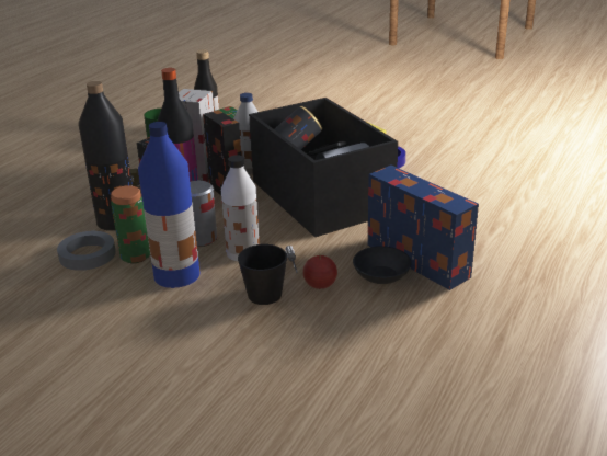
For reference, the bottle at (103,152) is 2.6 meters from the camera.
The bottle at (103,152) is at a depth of 2.6 meters.
